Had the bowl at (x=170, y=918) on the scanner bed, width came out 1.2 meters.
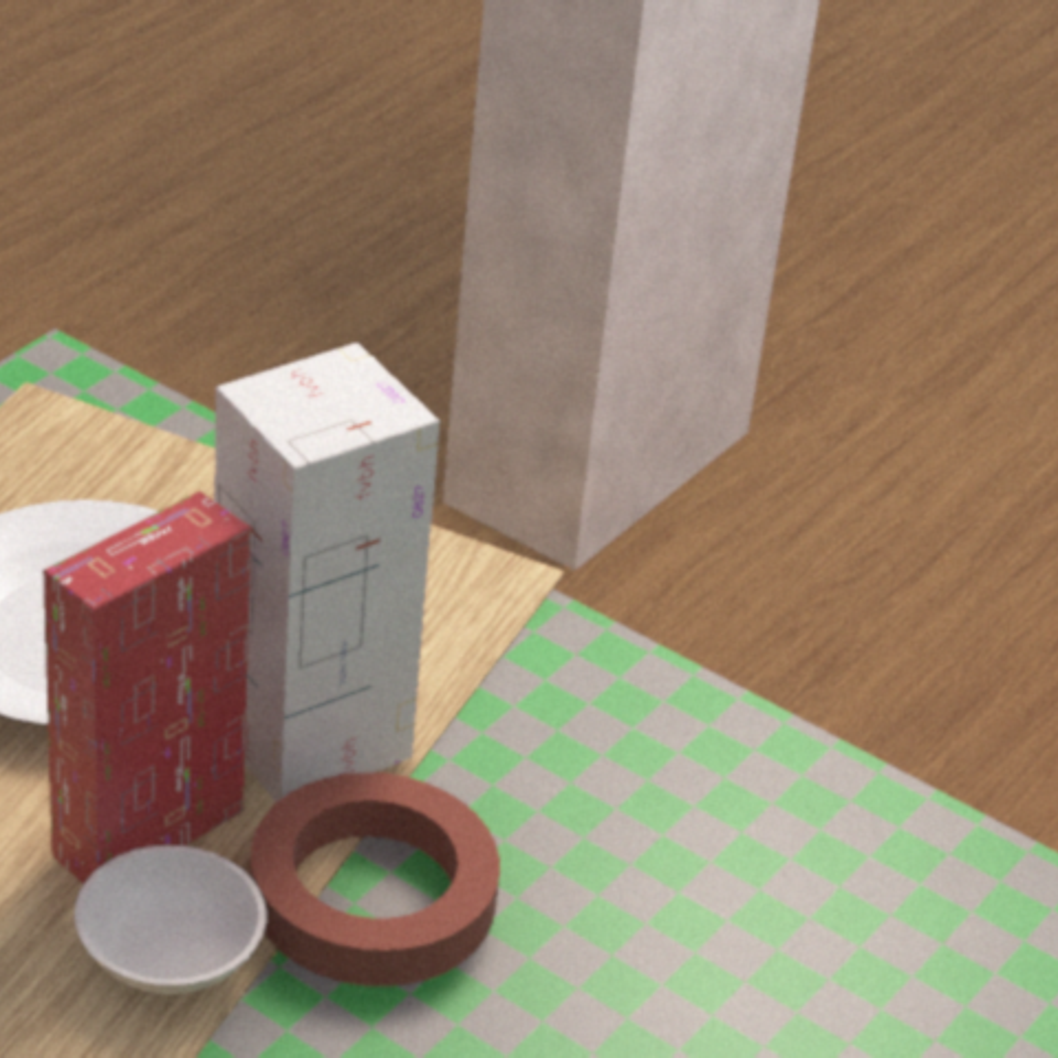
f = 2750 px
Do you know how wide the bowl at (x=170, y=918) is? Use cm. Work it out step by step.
1.2 meters can't be right, so I'll go by the picture.
Depth ≈ 124.0 cm
Opposite edges: (76, 920), (263, 920)
Apparent size = 263 - 76 = 187 px
Actual size = depth * apparent size / focal length = 124.0 * 187 / 2750 = 8.4 cm
